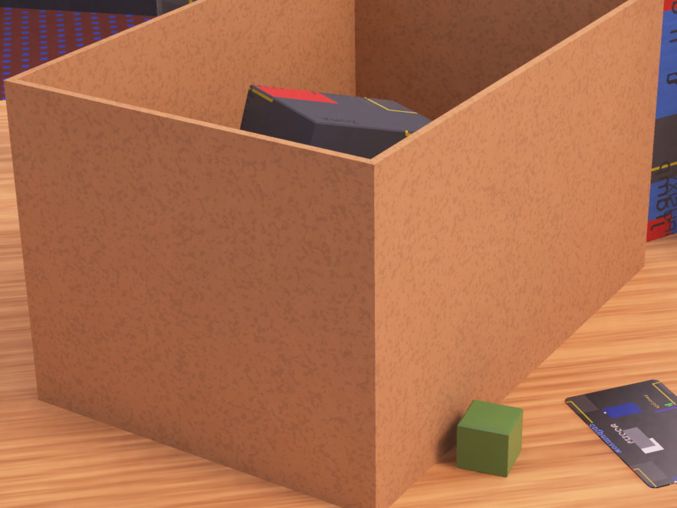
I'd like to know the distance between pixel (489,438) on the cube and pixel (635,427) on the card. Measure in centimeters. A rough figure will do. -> roughly 9 centimetres
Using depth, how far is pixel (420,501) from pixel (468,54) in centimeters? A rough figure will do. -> roughly 32 centimetres
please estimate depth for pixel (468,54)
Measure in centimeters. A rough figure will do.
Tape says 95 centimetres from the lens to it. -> 95 centimetres
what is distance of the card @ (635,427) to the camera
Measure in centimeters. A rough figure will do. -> roughly 78 centimetres
